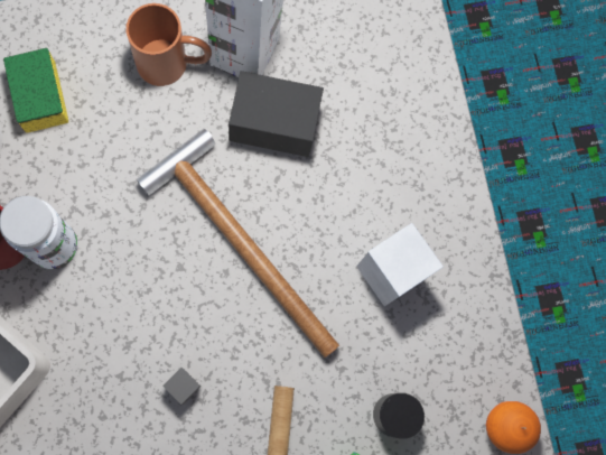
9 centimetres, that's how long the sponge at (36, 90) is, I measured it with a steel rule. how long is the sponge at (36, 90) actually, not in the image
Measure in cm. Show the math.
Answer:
True span = 9.0 cm, as given
No estimate is needed, so the answer is 9.0 cm.
